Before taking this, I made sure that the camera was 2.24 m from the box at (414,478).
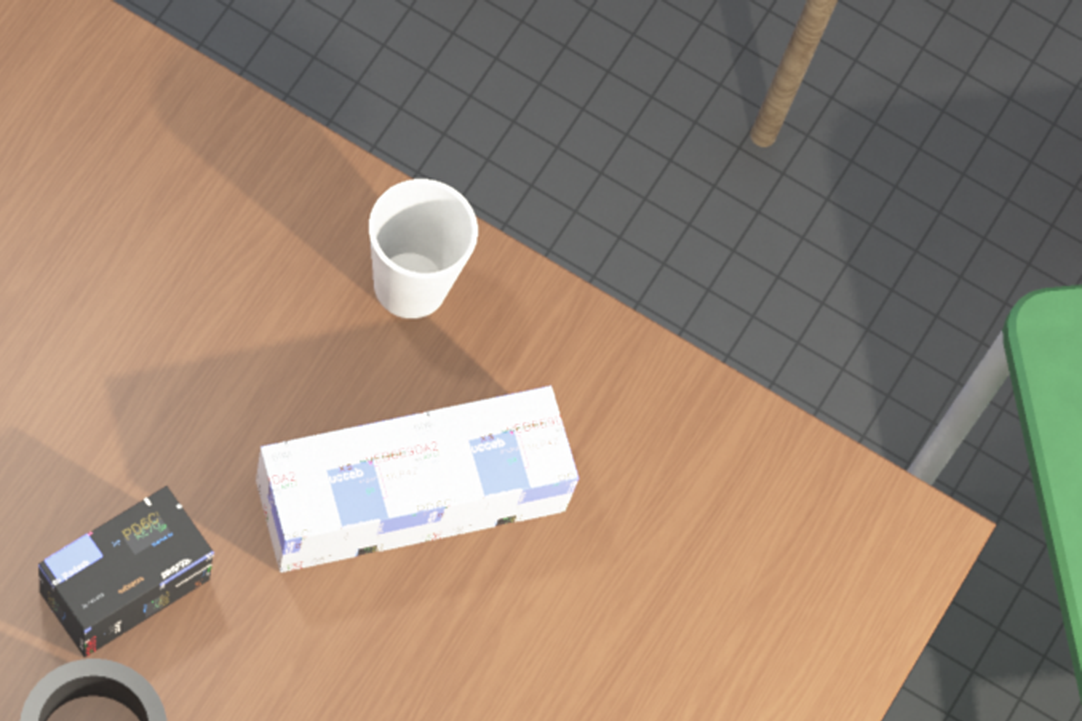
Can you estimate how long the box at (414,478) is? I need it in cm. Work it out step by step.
Distance from the camera = 224.0 cm (your figure)
Edge pixels: (264, 511), (567, 445)
Size in pixels = √((567 − 264)² + (511 − 445)²) = 310 px
Focal length ≈ 3210 px
Physical size = distance from the camera × size in pixels ÷ focal length = 224.0 × 310 ÷ 3210 = 21.6 cm
